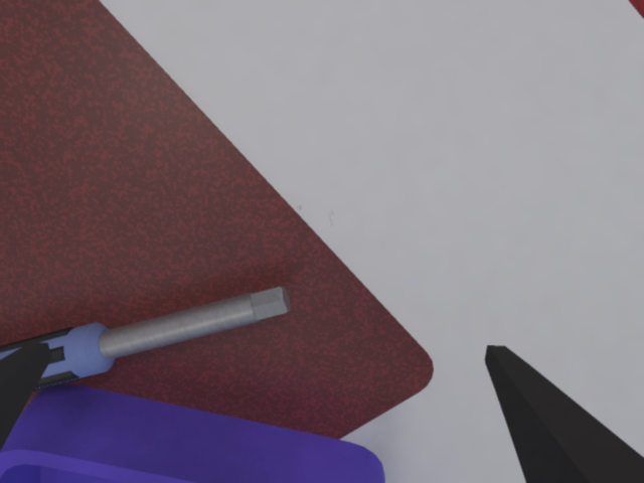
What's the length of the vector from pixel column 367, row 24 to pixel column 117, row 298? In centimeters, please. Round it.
12 centimetres
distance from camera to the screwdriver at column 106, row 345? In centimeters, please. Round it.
16 centimetres
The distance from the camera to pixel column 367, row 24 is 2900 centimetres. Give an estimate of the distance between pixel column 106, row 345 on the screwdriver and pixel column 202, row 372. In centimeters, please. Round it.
4 centimetres
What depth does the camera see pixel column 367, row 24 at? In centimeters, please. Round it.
It looks closer to 13 centimetres, so I'd double-check that 2900 centimetres.
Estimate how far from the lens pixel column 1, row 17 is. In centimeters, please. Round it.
13 centimetres
